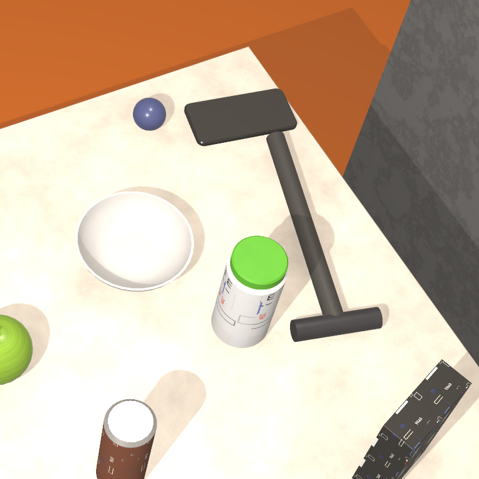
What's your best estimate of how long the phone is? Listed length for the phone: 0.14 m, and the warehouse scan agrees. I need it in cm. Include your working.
Real size = 14.0 cm, as given
Answer: 14.0 cm
